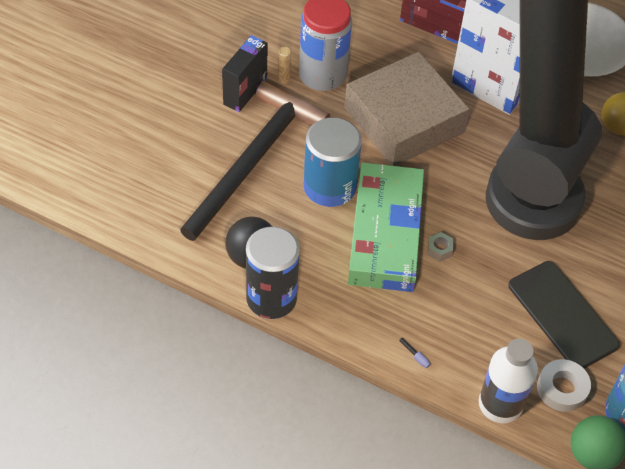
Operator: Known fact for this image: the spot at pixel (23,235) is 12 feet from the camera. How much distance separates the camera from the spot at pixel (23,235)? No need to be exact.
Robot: 12 feet
